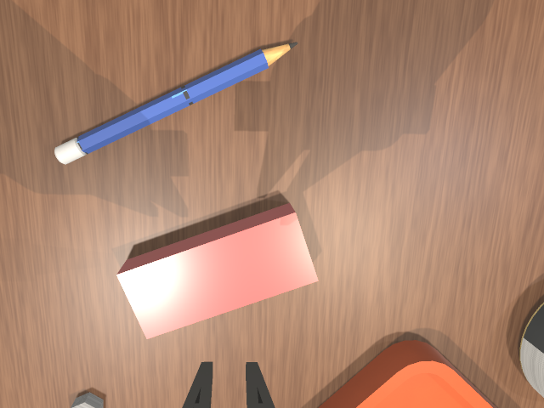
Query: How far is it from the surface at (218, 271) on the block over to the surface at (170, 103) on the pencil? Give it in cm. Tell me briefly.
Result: My estimate is 8.5 cm.
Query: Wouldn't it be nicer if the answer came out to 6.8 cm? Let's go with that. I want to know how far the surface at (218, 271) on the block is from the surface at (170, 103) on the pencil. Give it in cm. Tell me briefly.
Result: Approximately 8.5 cm.
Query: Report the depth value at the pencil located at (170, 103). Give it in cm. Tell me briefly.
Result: About 18.4 cm from the camera.
